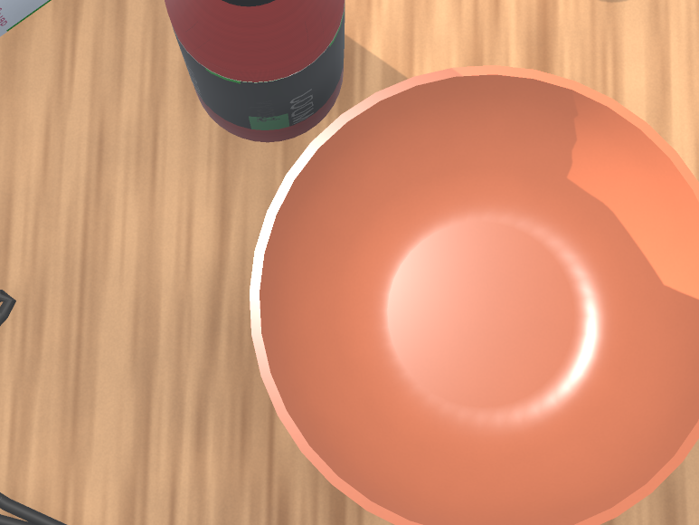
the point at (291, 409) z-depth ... 0.379 meters
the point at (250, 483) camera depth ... 0.408 meters
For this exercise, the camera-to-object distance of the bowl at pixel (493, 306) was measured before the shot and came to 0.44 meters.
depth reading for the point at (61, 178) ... 0.451 meters
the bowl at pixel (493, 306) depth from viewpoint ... 0.44 meters
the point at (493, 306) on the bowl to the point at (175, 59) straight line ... 0.144 meters
